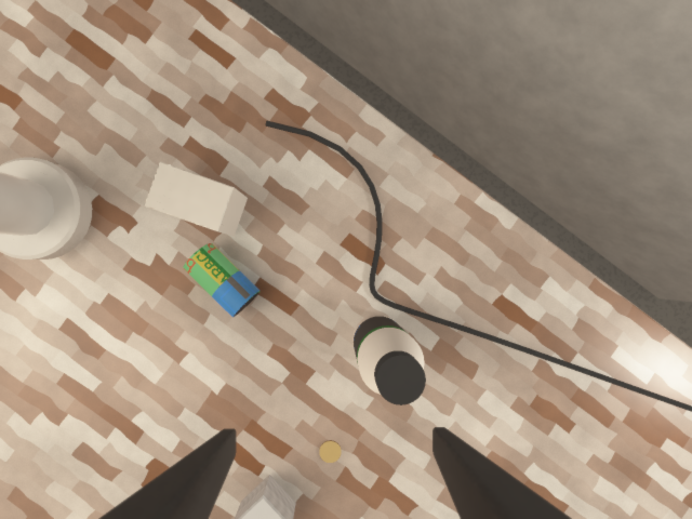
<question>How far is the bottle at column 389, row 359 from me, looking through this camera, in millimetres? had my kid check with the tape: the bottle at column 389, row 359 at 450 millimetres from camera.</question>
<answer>450 millimetres.</answer>
